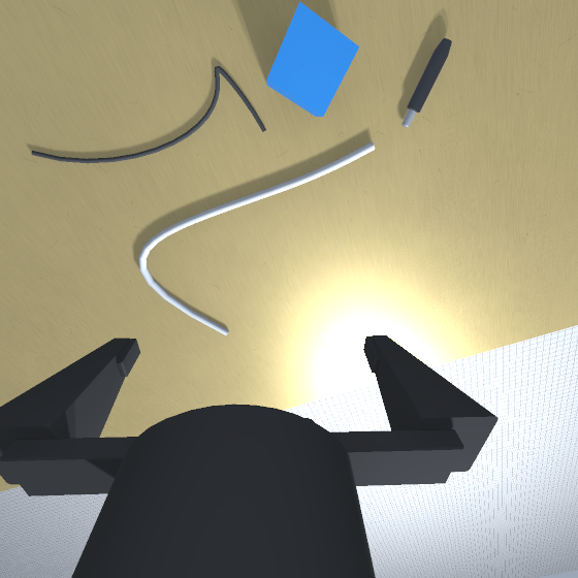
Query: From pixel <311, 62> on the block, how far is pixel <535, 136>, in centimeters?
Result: 18.3
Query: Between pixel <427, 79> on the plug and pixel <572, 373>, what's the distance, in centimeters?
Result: 200.1
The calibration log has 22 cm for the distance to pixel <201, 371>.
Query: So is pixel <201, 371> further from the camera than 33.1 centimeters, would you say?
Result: no
